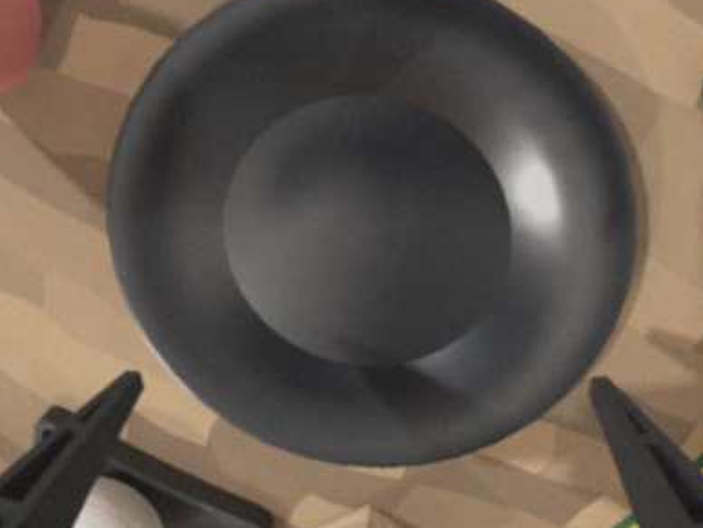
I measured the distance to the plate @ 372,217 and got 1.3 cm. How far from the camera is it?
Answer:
That 1.3 cm doesn't fit this picture. I'd estimate 17 cm.
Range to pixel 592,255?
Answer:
15.4 cm
